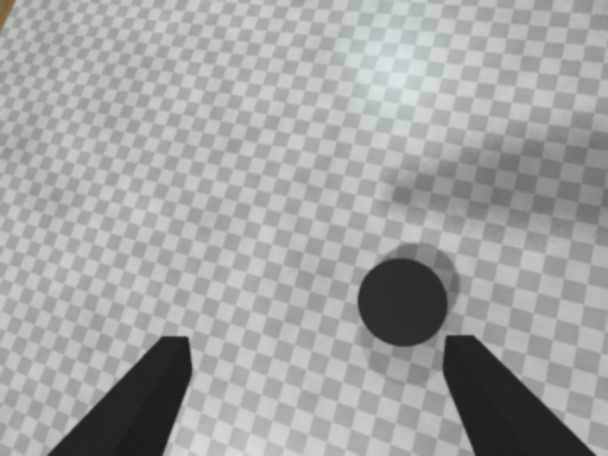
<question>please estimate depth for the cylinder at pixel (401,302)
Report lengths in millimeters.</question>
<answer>About 235 mm.</answer>
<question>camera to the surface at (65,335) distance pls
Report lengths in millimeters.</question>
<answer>About 306 mm.</answer>
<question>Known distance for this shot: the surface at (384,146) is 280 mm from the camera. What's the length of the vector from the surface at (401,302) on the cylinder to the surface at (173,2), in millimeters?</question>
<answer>About 319 mm.</answer>
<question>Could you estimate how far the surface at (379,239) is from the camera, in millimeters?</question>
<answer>About 265 mm.</answer>
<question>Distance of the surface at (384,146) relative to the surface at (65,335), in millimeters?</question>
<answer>About 268 mm.</answer>
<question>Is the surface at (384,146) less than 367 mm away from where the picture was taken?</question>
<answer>Yes.</answer>
